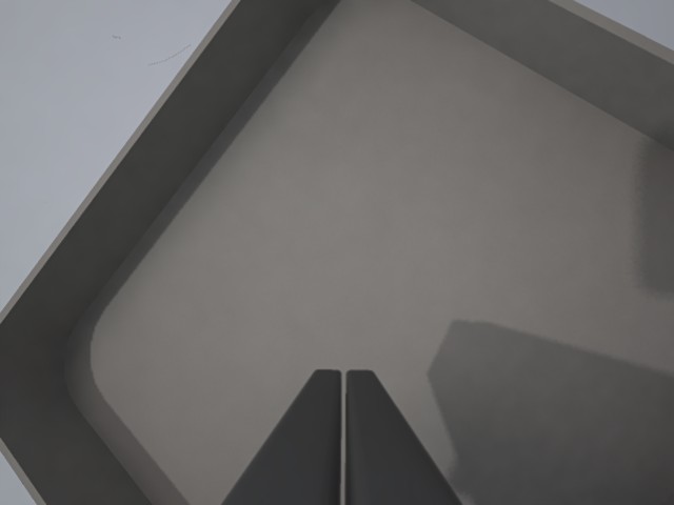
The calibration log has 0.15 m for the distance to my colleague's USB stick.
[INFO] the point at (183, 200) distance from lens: 0.149 m.
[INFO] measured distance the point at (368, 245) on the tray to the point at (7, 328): 0.117 m.
